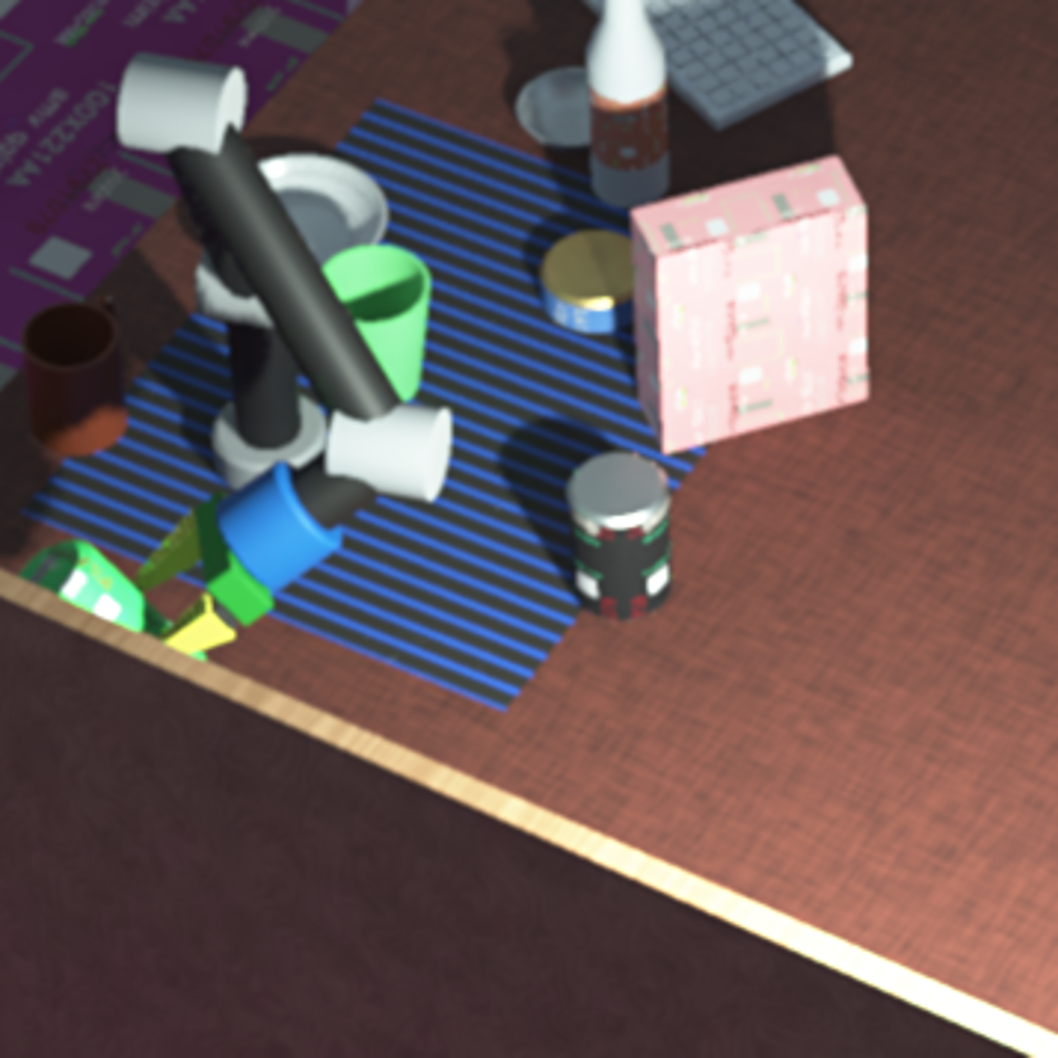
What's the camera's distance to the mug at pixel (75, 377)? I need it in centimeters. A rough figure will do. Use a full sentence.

Measured from the camera, the mug at pixel (75, 377) is 512 centimeters away.

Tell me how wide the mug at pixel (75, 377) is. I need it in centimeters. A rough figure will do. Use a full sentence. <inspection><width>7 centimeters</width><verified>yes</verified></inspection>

The physical width of the mug at pixel (75, 377) comes out to 7 centimeters.

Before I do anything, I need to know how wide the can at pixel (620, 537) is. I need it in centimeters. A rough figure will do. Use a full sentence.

The can at pixel (620, 537) has a width of 7 centimeters.

